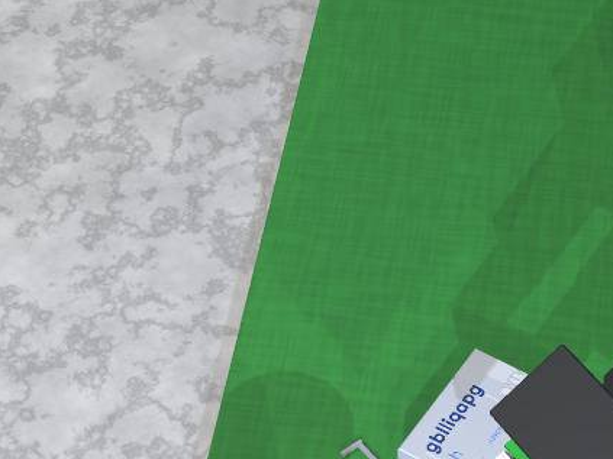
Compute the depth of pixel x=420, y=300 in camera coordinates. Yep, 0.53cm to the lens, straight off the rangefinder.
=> That 0.53cm doesn't fit this picture. I'd estimate 130.3cm.
